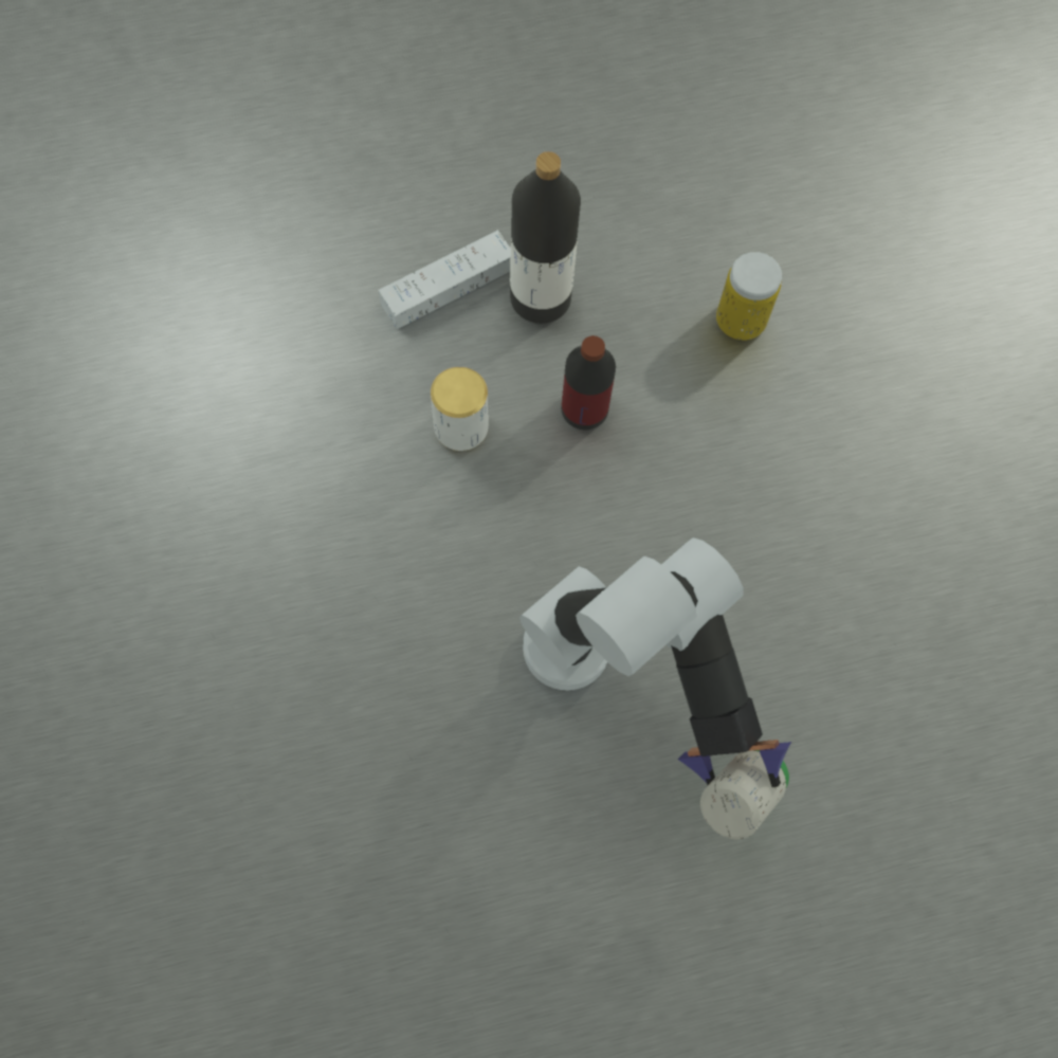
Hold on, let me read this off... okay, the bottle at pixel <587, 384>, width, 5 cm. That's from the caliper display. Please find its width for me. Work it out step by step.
Real span ≈ 5.0 cm (as stated)
There's nothing to calculate: the width is 5.0 cm.
